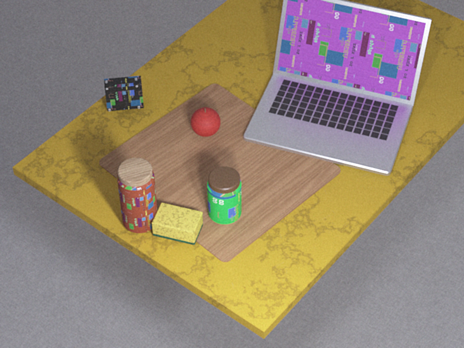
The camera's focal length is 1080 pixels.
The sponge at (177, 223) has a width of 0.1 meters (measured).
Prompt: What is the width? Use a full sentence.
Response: The width across the sponge at (177, 223) works out to 0.1 meters.

